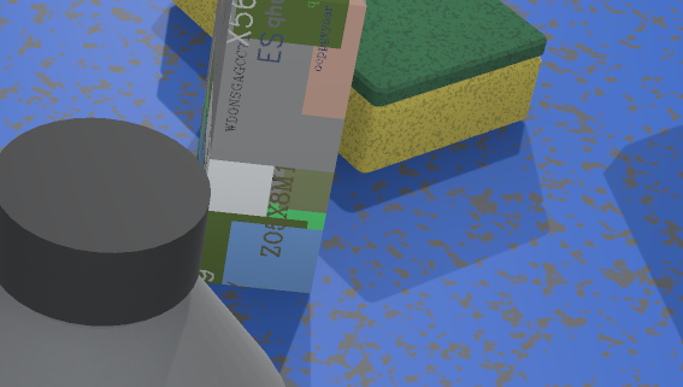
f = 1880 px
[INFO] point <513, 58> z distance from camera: 52 centimeters
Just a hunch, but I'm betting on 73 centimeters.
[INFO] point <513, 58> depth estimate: 52 centimeters
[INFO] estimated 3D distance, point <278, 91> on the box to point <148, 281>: 18 centimeters
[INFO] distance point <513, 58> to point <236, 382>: 26 centimeters
